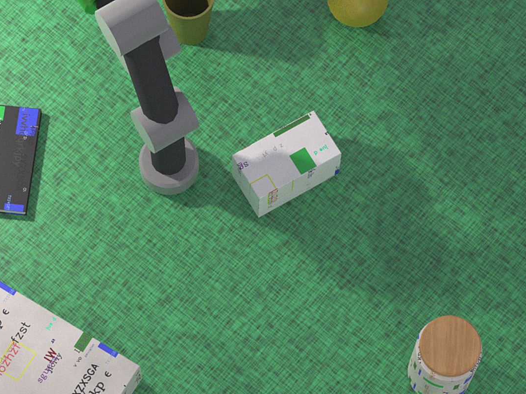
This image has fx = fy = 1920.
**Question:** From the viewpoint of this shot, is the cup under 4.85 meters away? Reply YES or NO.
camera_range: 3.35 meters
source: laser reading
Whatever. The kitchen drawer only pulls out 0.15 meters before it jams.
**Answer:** YES

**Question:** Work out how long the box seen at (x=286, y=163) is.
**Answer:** 0.18 meters

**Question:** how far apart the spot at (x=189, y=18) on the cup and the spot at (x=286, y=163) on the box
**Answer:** 0.31 meters

